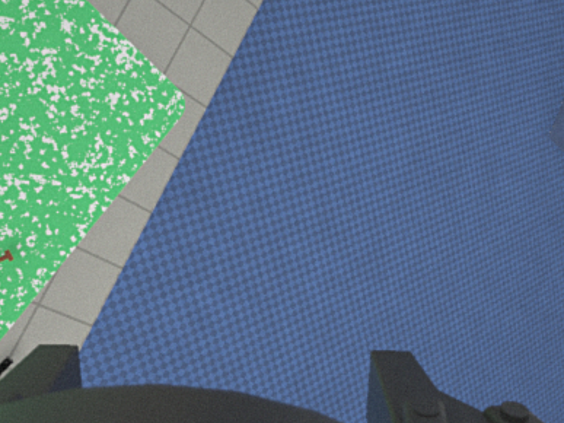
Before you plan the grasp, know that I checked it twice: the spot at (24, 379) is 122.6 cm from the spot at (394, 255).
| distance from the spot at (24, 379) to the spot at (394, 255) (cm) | 122.6 |
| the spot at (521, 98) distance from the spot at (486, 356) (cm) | 66.6 |
